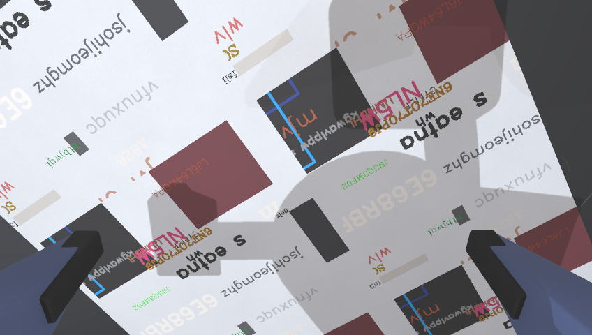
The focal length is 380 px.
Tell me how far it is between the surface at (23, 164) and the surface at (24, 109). 2.3 cm
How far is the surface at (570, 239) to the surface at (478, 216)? 4.6 cm
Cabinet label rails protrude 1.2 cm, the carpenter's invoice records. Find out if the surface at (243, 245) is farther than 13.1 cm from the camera yes
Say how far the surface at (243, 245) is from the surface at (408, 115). 9 cm
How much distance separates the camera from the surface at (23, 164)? 15.3 cm
